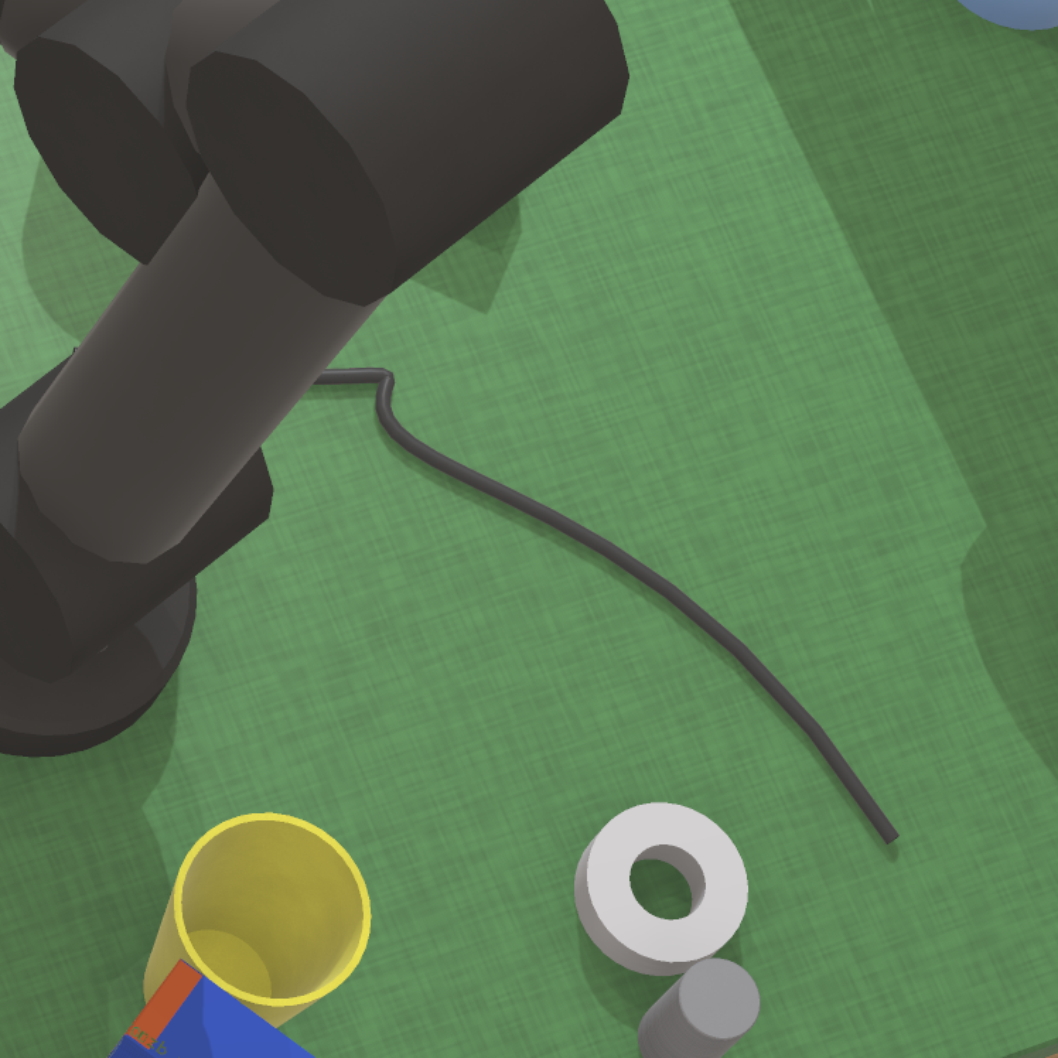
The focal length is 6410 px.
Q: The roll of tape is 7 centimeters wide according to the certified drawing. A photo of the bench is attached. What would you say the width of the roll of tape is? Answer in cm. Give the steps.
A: True size ≈ 7.0 cm (from the question)
So the width is 7.0 cm.
